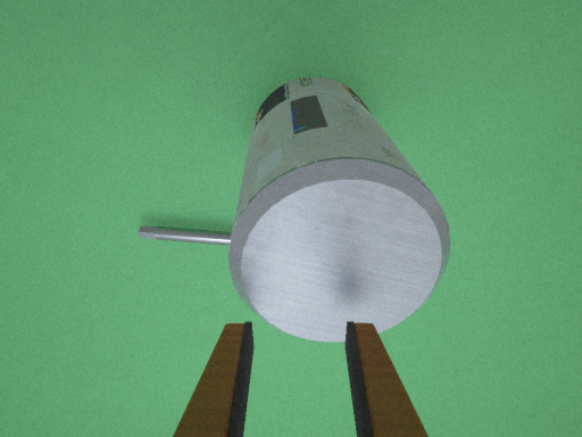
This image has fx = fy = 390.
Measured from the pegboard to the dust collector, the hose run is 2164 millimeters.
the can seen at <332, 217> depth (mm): 105
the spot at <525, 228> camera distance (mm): 254
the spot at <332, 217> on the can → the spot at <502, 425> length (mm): 366
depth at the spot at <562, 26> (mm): 195
